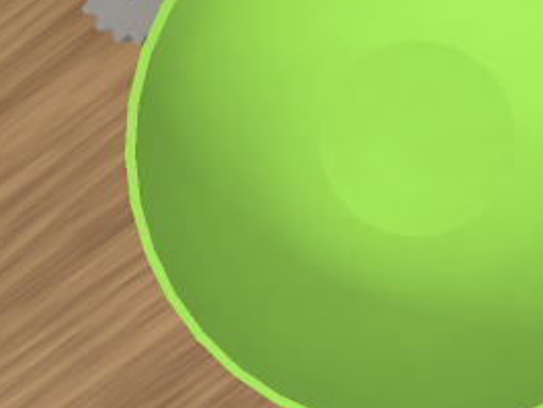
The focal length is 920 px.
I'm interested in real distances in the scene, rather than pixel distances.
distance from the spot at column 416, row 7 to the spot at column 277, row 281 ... 10.8 centimetres.
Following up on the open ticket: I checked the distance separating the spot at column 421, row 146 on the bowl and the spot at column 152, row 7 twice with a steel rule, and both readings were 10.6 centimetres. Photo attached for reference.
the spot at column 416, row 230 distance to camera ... 33.3 centimetres.
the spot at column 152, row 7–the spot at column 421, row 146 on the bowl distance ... 10.6 centimetres.
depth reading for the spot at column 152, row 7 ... 32.6 centimetres.
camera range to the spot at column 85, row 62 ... 34.4 centimetres.
